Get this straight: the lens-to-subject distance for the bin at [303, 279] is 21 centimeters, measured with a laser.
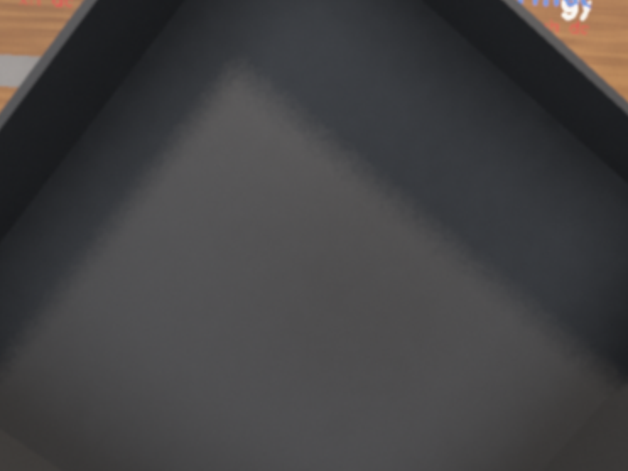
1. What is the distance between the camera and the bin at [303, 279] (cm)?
That's 21 centimeters.
